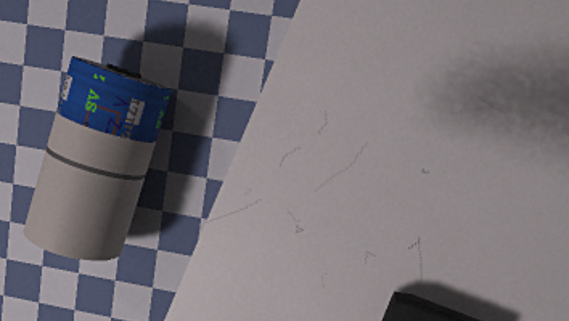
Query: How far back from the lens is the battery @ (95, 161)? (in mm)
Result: Approximately 174 mm.
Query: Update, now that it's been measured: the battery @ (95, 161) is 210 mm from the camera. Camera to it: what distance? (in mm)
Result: 210 mm from the camera.
